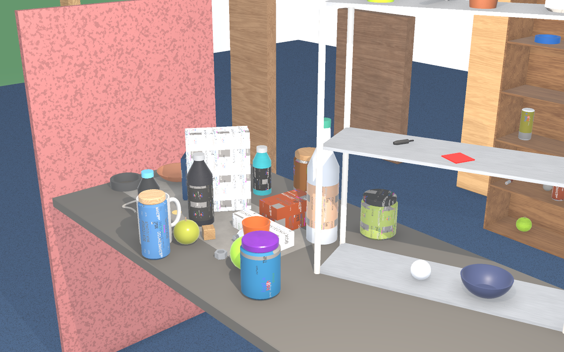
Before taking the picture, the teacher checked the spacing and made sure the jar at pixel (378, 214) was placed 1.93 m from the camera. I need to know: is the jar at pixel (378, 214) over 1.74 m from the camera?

Yes.

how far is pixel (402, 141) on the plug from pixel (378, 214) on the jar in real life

0.33 m.

